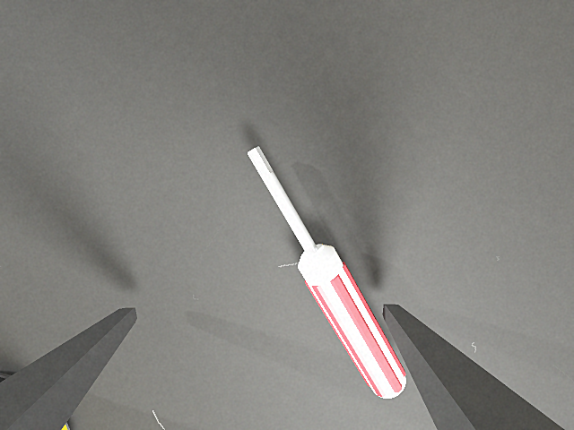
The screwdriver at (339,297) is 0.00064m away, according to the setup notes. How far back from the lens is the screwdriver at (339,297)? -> That 0.00064m doesn't fit this picture. I'd estimate 0.101m.
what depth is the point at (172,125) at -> Roughly 0.101m.
